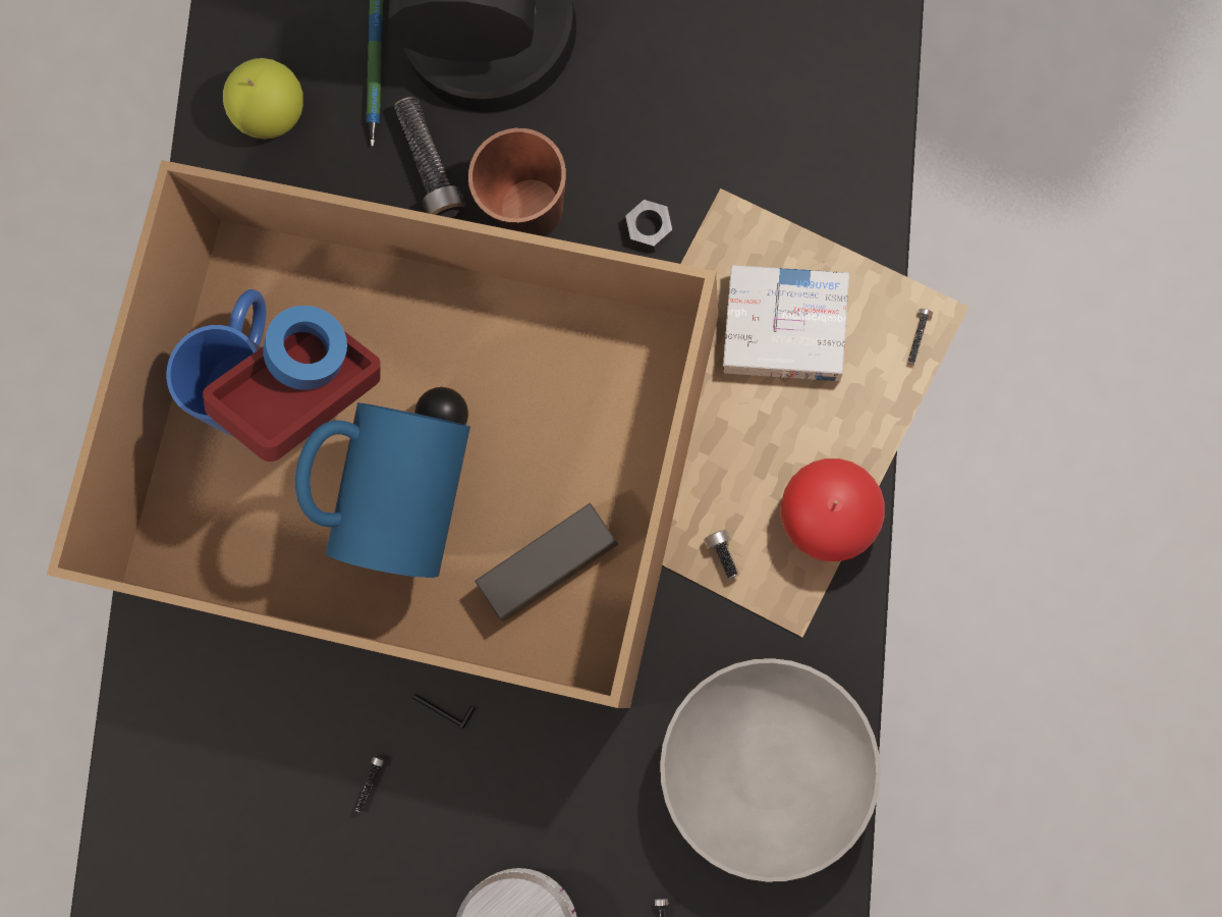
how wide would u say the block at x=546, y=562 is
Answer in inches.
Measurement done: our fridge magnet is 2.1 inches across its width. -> 1.4
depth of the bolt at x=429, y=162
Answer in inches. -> 47.6
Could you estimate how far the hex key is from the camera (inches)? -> 45.9
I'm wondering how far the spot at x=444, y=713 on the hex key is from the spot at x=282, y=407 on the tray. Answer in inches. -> 10
